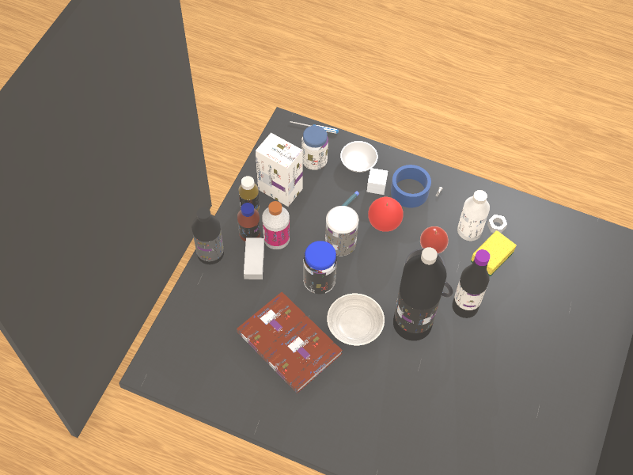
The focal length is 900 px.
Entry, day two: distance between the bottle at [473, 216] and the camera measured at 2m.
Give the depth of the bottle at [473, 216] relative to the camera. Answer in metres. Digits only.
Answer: 2
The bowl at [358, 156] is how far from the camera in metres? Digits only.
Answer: 2.2
